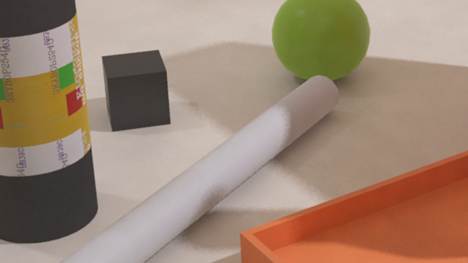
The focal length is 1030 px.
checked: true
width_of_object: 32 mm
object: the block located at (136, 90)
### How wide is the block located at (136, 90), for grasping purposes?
32 mm

